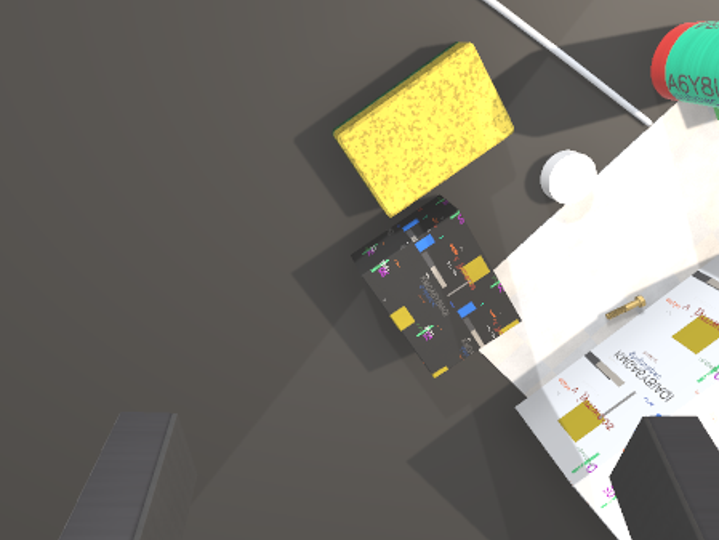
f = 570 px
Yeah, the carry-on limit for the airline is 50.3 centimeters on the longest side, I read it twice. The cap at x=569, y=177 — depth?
41.1 centimeters
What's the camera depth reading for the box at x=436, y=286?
39.2 centimeters
